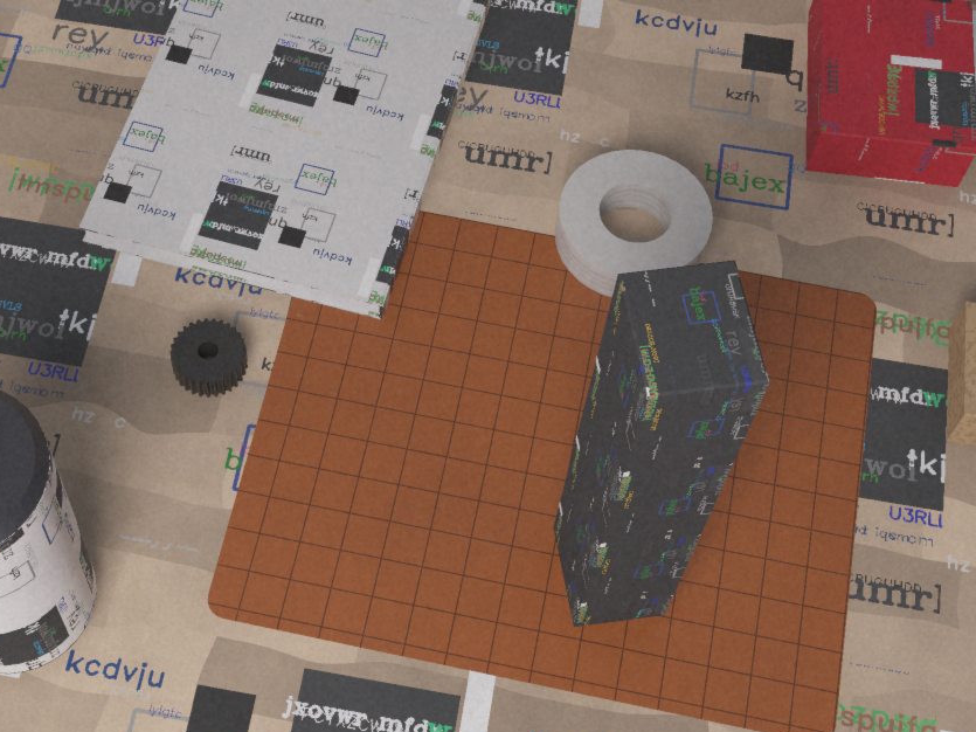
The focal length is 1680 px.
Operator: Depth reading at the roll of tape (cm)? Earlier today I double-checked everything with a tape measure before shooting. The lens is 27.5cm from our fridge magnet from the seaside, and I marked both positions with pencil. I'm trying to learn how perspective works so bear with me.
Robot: Roughly 74.2cm
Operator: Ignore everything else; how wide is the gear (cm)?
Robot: Roughly 3.1cm
